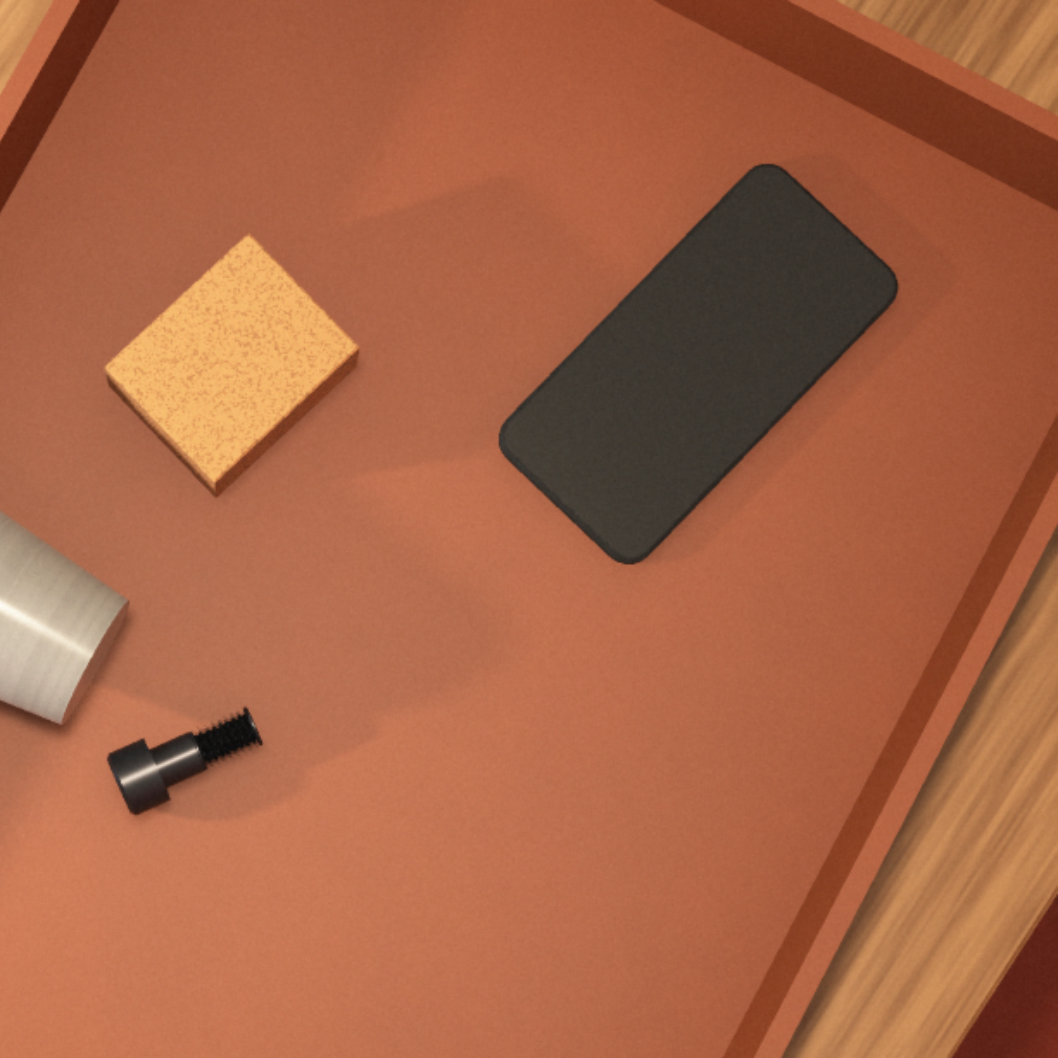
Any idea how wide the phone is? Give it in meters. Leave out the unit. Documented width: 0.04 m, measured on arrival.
0.04
